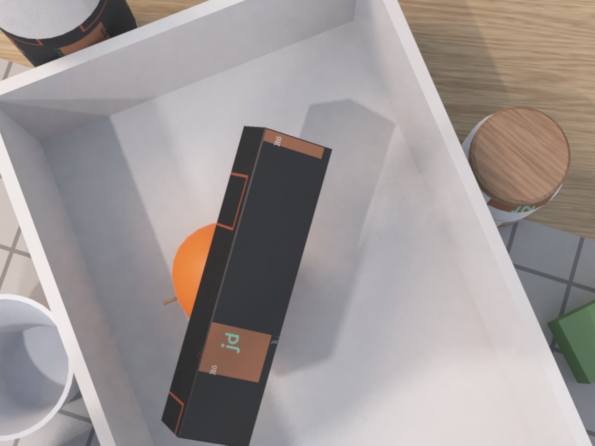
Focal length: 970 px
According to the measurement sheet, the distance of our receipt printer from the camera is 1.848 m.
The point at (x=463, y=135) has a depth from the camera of 0.703 m.
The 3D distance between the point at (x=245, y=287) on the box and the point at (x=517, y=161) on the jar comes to 0.185 m.
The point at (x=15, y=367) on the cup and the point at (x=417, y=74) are 0.341 m apart.
